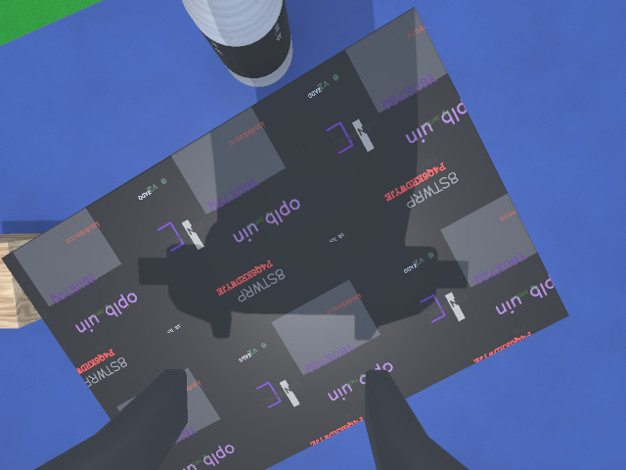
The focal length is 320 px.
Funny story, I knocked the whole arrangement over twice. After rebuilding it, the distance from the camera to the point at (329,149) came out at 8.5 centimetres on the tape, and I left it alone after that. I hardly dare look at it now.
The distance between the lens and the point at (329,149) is 8.5 centimetres.
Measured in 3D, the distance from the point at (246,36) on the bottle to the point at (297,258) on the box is 7.7 centimetres.
